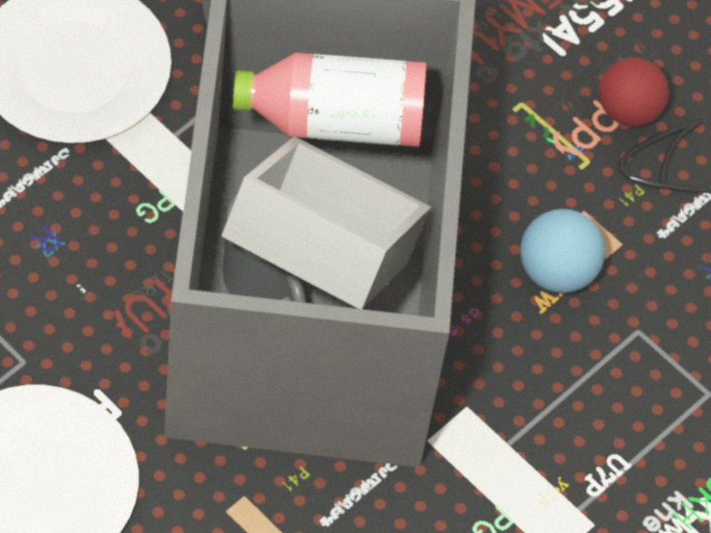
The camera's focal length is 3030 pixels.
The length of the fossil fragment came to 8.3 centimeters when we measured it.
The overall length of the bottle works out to 14 centimeters.
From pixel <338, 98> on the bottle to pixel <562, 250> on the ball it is 24 centimeters.
